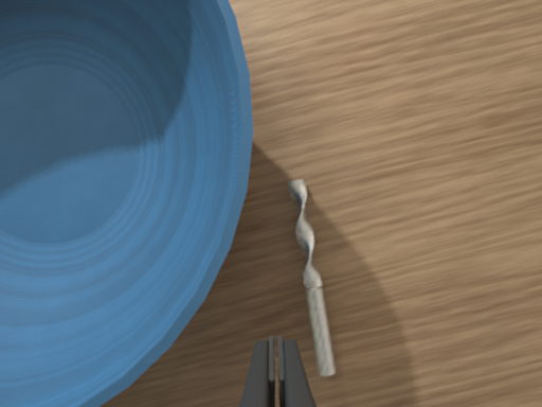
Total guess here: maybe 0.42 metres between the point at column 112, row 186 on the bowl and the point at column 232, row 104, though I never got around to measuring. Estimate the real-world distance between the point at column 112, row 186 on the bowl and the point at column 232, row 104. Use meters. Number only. 0.075
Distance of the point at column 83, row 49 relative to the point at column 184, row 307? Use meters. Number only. 0.12
